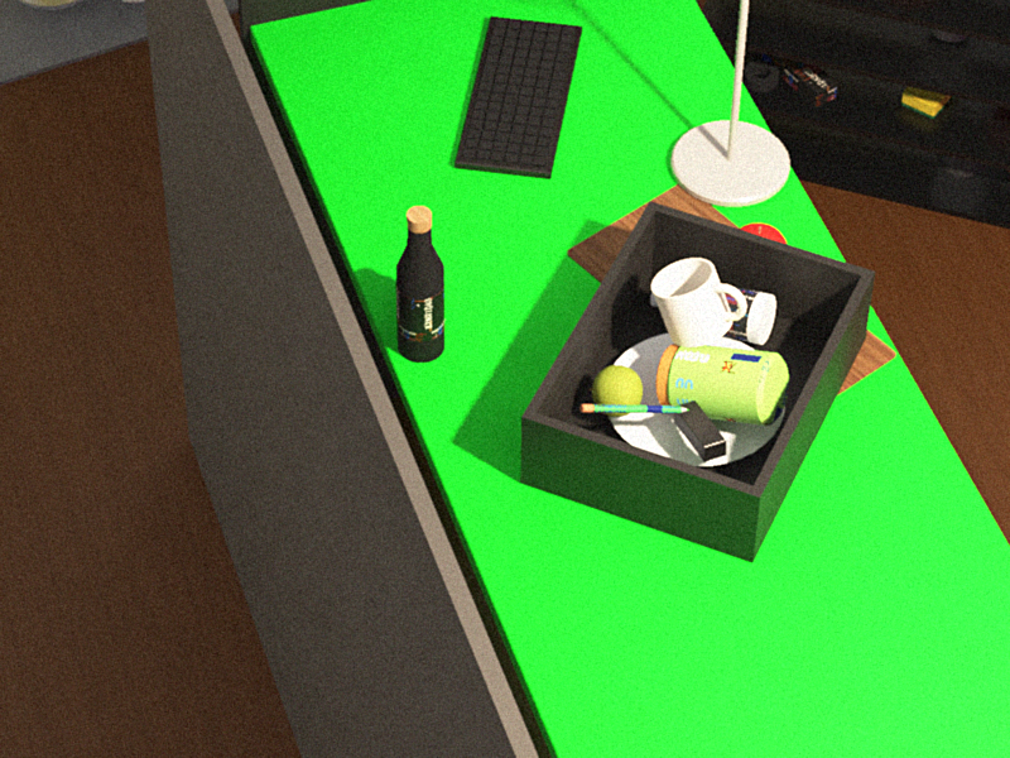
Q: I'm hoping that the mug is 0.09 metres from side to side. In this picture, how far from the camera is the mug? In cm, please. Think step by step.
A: True size ≈ 8.6 cm
Edges: (663, 317), (726, 285)
Size in pixels = √((726 - 663)² + (317 - 285)²) = 71 px
Focal length ≈ 3020 px
Distance from the camera = focal length × true size / size in pixels = 3020 × 8.6 / 71 = 365.8 cm
